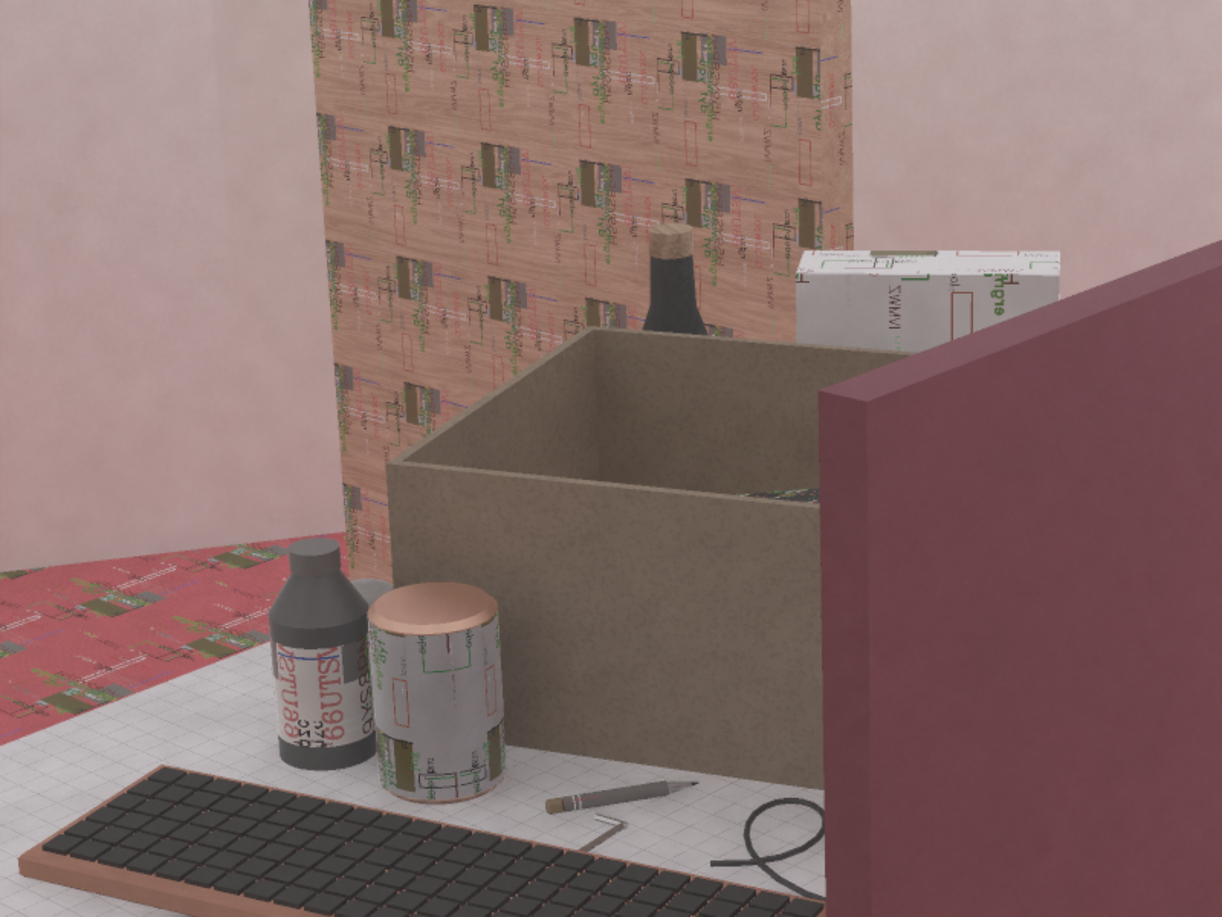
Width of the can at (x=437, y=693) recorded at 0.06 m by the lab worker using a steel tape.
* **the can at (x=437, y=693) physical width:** 0.06 m.
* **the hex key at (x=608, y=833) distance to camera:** 1.31 m.
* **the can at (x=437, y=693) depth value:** 1.33 m.
